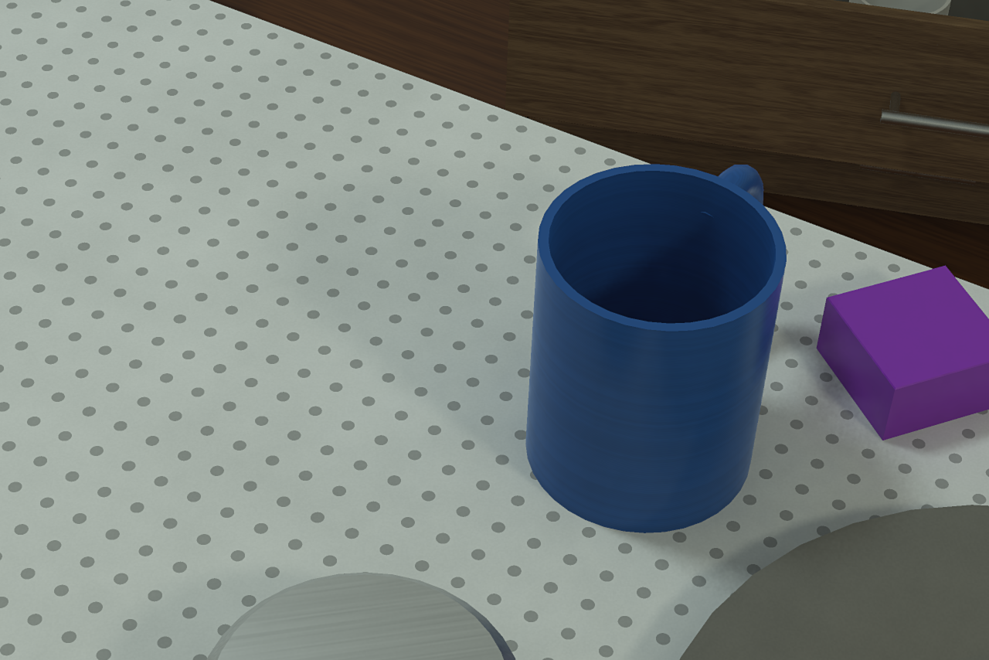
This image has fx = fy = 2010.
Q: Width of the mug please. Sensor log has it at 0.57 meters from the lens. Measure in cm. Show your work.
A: Depth = 57.0 cm, as given
Endpoints: (531, 339), (770, 353)
Size in the image = √((770 - 531)² + (353 - 339)²) = 239 px
Real size = depth · size in the image / focal length = 57.0 · 239 / 2010 = 6.8 cm
